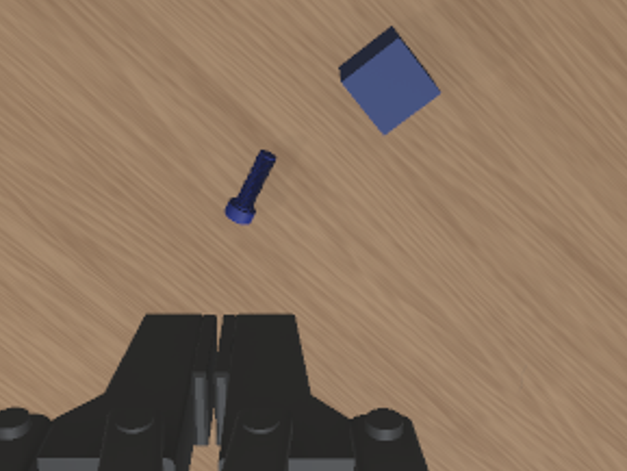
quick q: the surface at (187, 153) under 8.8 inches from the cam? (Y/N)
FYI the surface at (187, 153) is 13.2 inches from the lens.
N
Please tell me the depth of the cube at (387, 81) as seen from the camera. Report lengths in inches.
11.7
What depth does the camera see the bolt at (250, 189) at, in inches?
13
